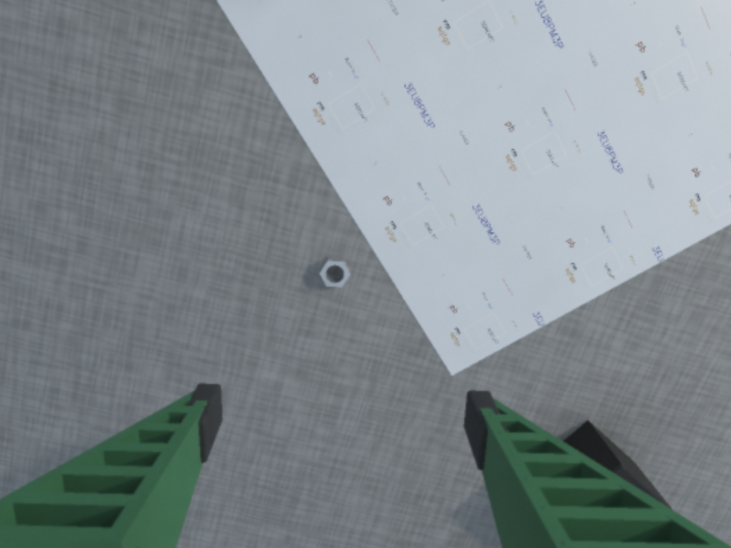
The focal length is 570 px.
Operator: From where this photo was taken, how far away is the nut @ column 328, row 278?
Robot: 274 millimeters
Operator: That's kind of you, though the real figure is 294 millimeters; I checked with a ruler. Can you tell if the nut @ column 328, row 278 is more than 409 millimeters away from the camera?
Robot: Nope
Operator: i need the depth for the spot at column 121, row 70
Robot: 262 millimeters
